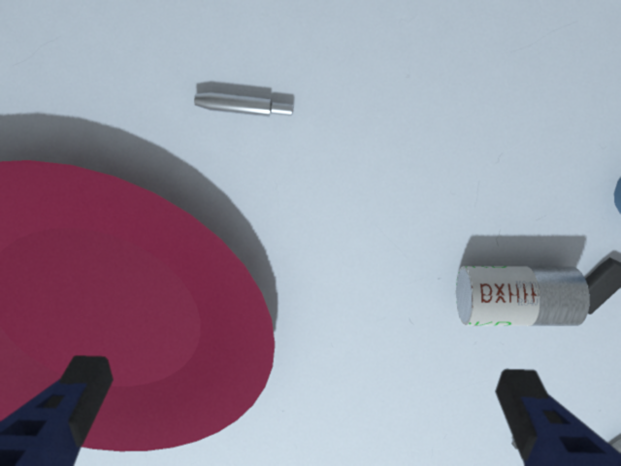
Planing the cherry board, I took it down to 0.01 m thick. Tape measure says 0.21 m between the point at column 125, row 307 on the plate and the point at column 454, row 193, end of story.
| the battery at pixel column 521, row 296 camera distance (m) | 0.256 |
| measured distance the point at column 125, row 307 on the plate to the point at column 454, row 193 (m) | 0.21 |
